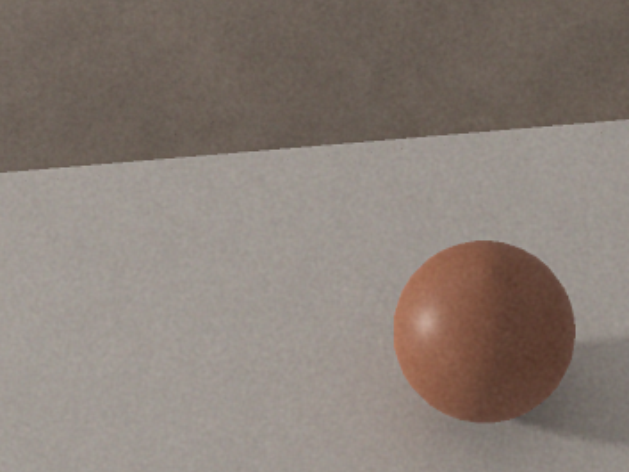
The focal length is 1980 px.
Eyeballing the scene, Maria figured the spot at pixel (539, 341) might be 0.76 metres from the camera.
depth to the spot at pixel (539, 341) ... 0.45 metres.
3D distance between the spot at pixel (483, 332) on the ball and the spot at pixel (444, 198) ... 0.09 metres.
